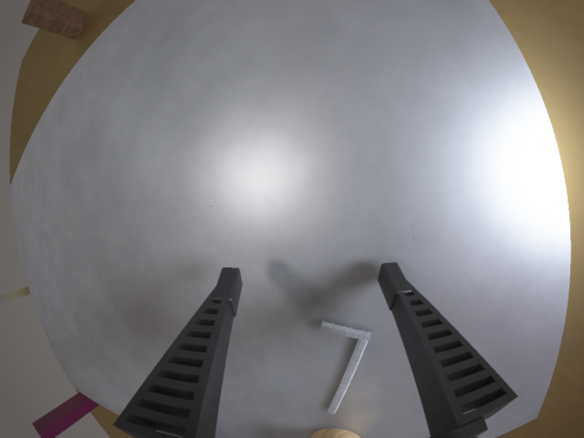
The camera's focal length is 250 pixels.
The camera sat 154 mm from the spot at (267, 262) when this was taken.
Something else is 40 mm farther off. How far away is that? 194 mm.
